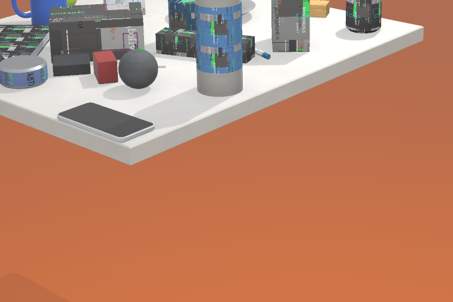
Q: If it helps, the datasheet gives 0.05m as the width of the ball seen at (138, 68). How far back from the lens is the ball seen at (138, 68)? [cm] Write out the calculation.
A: Physical size ≈ 5.0 cm (given)
Edge pixels: (118, 68), (158, 68)
Size in pixels = 158 - 118 = 40 px
Focal length ≈ 1070 px
Depth = focal length · physical size / size in pixels = 1070 · 5.0 / 40 = 133.8 cm
